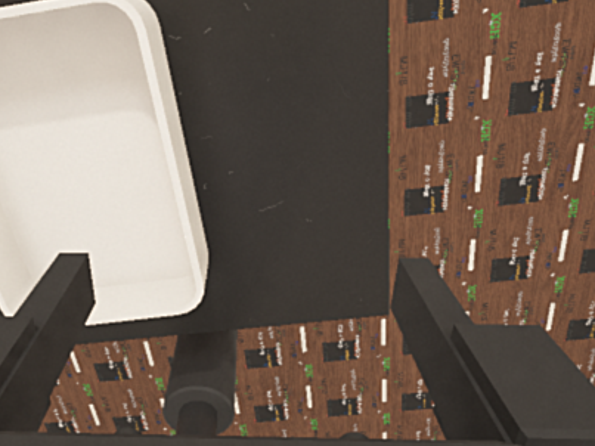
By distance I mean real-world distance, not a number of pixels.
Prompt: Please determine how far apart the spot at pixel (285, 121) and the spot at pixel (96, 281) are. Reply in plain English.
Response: My estimate is 10.6 inches.

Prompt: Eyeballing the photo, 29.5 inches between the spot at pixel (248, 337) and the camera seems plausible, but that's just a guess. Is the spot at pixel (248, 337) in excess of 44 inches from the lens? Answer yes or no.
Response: Yes.

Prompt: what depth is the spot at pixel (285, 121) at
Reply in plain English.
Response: Around 17 inches.

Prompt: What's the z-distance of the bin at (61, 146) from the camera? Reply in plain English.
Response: Looks like 16.5 inches.

